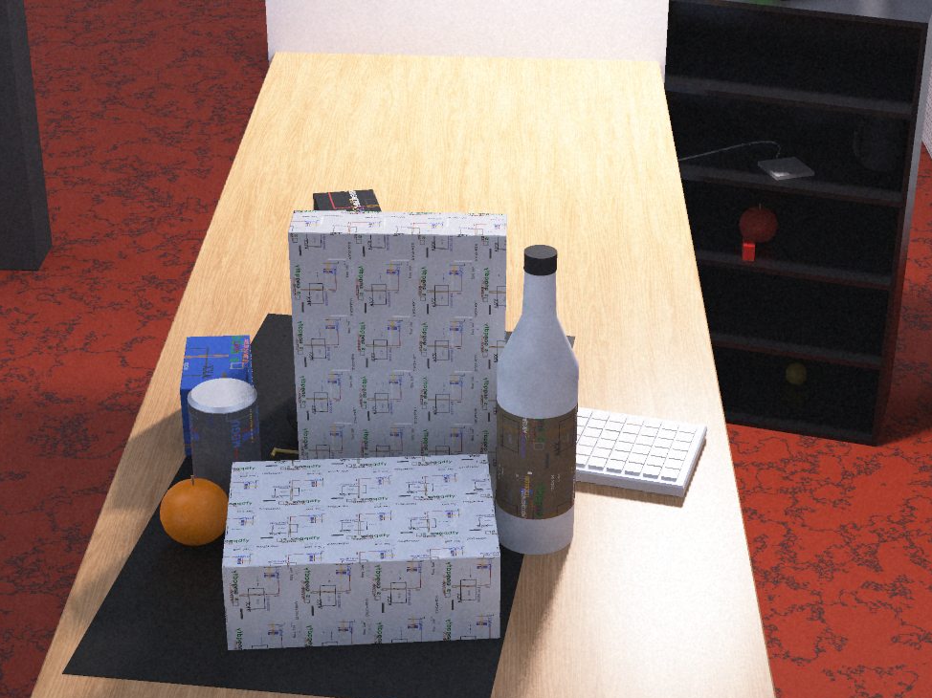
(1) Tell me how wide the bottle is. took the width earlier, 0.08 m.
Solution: 0.08 m
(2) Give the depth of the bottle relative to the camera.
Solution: Depth: 1.83 m.
